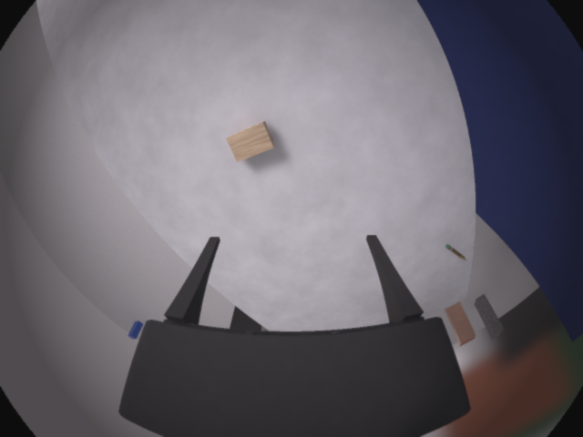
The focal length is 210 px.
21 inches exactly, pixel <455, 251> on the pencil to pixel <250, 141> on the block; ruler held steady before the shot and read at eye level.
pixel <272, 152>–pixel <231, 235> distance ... 8 inches
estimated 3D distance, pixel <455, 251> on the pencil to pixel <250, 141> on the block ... 21 inches
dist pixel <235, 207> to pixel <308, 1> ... 15 inches
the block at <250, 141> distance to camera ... 12 inches
